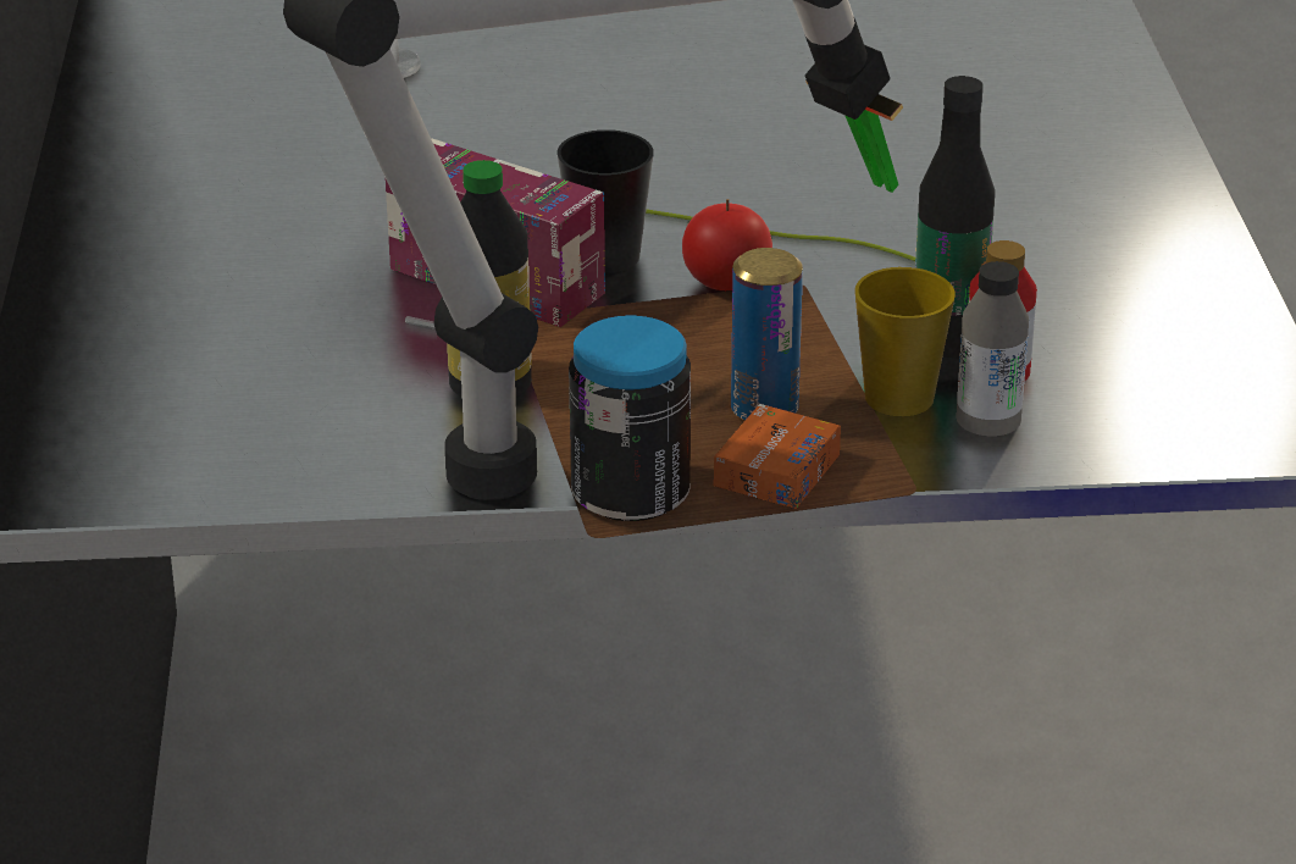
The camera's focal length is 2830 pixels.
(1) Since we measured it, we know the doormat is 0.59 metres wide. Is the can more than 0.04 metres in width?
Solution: Yes
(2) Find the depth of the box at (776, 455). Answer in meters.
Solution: 2.12 metres
